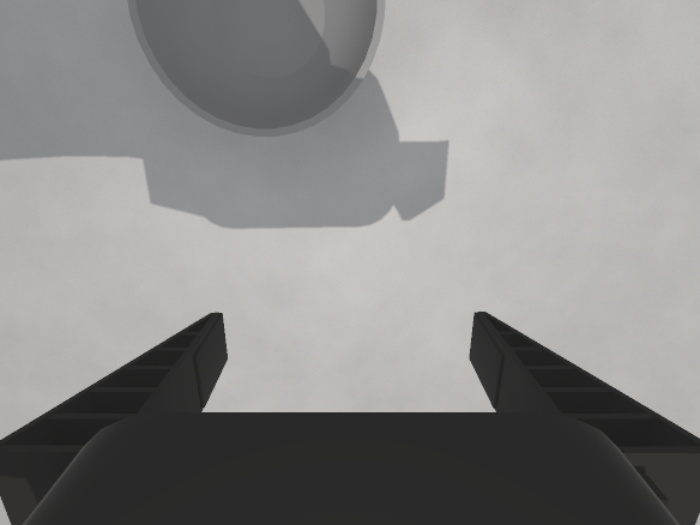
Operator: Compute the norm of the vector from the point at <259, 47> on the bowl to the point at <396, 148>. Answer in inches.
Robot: around 2.9 inches
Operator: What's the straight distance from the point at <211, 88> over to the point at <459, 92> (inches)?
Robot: around 4.3 inches
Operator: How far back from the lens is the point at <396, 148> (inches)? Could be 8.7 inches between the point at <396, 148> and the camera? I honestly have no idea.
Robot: around 8 inches
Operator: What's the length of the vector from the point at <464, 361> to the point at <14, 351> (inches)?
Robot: around 10.2 inches
